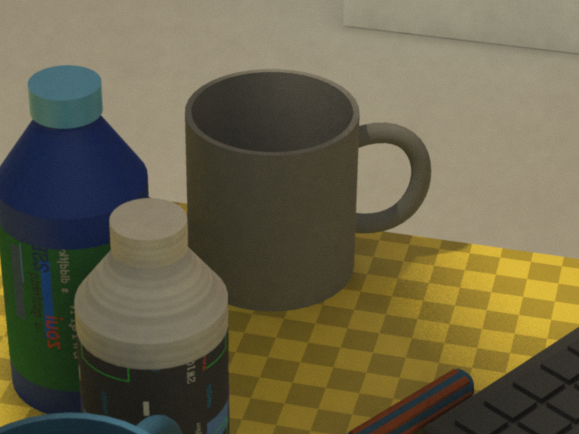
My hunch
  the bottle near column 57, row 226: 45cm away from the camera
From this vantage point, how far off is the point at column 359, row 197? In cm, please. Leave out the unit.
206.3
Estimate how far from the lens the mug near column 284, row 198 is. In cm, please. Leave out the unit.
81.1
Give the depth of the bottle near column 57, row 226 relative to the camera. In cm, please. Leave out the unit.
72.2
